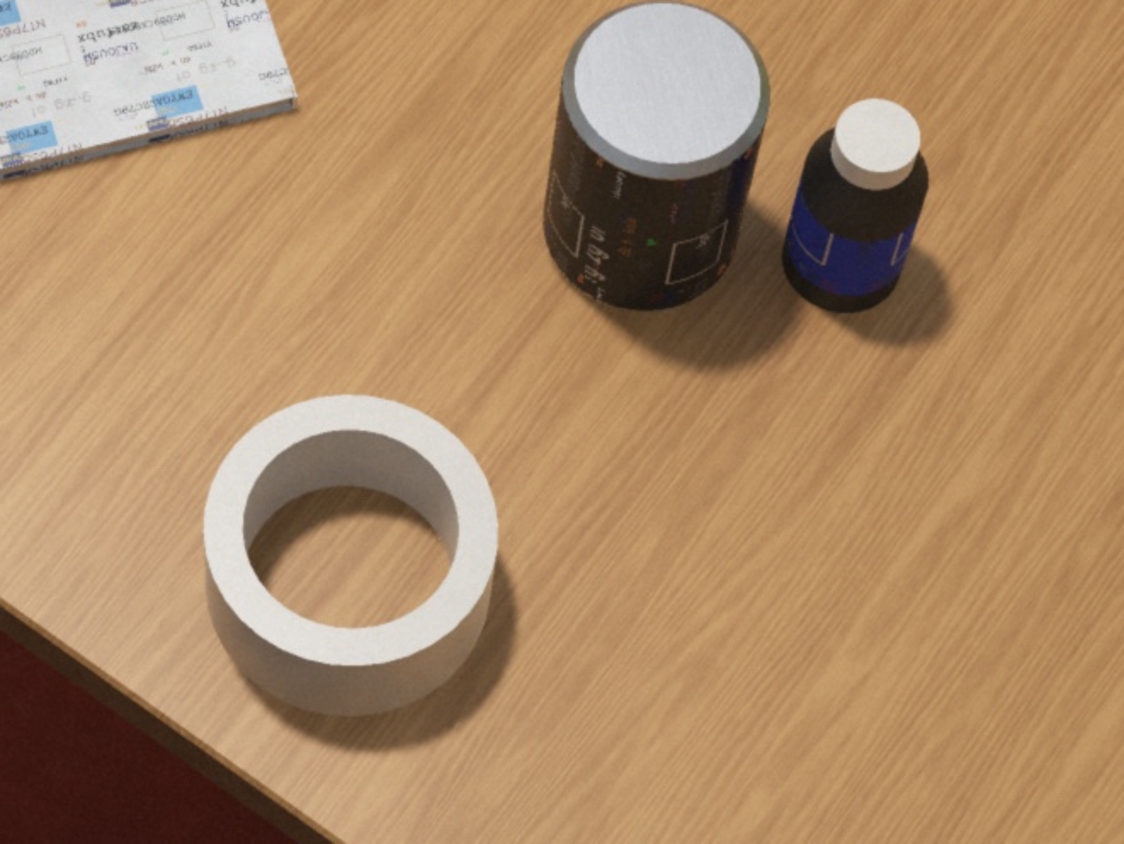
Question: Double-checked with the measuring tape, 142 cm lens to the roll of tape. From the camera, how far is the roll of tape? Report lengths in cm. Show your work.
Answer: Depth ≈ 142.0 cm (from the question)
No estimate is needed, so the answer is 142.0 cm.
